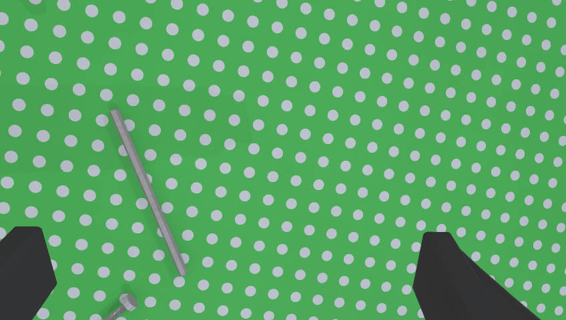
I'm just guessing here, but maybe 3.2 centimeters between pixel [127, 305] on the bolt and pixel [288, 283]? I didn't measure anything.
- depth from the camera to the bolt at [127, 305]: 18.5 centimeters
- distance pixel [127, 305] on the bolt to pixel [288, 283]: 7.5 centimeters
